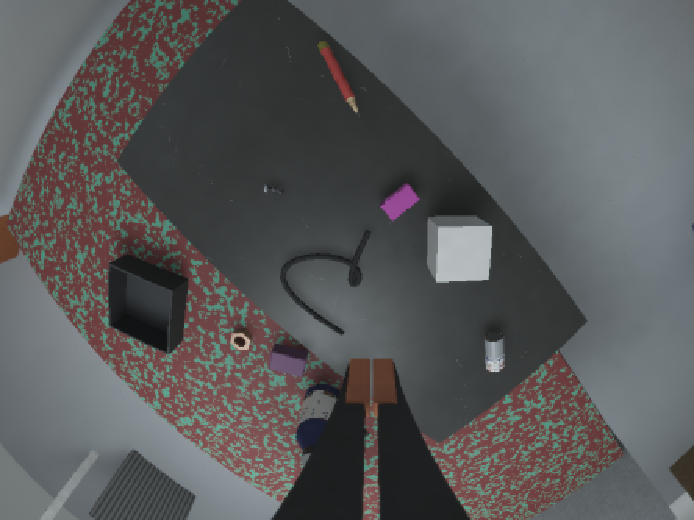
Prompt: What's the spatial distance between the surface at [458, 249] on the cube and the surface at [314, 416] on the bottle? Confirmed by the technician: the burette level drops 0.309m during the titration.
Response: Roughly 0.265m in a straight line.

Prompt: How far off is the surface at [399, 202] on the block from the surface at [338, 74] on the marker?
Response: Straight line: 0.155m.

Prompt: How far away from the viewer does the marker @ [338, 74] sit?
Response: It's roughly 0.33m from the lens.

